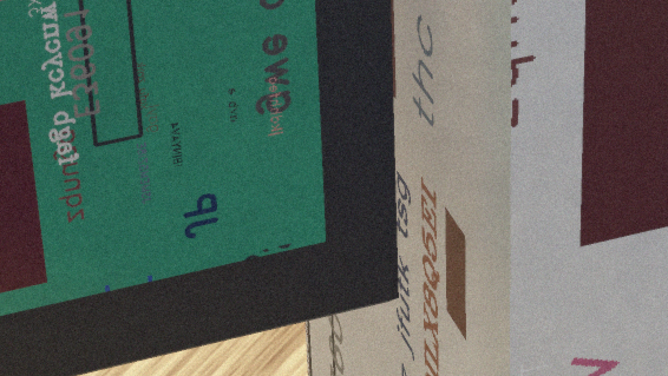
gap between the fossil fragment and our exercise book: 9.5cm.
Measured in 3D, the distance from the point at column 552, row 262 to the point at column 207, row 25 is 5.1cm.
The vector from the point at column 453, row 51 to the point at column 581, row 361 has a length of 4.1cm.
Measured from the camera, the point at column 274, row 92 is 26.7cm away.
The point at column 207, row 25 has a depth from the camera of 25.9cm.
